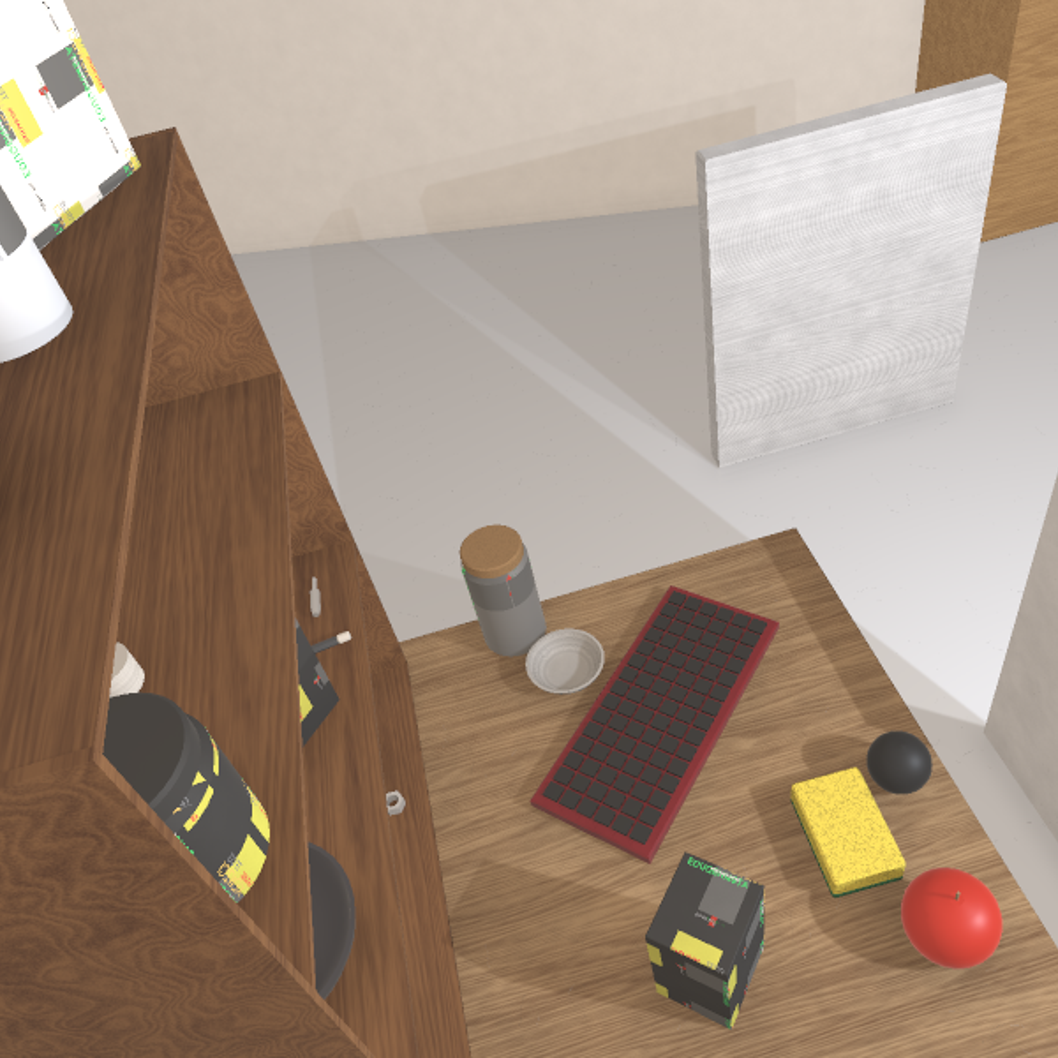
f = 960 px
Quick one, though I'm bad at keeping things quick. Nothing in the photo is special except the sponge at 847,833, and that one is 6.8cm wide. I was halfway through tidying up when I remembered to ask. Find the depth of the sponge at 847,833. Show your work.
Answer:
True size ≈ 6.8 cm (given)
Endpoints: (812, 846), (882, 816)
Size in the image = √((882 - 812)² + (846 - 816)²) = 76 px
Depth = focal length · true size / size in the image = 960 · 6.8 / 76 = 85.9 cm
